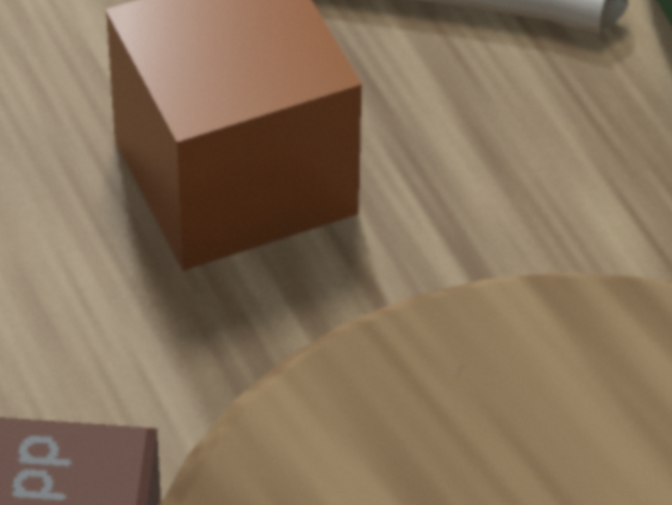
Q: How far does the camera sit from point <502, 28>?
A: 42.5 cm, roughly.
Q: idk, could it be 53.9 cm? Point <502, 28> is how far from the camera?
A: Point <502, 28> sits about 42.5 cm away.
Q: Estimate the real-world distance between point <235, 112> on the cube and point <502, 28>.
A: Around 6 cm.
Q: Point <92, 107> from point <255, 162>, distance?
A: Close to 3.8 cm.
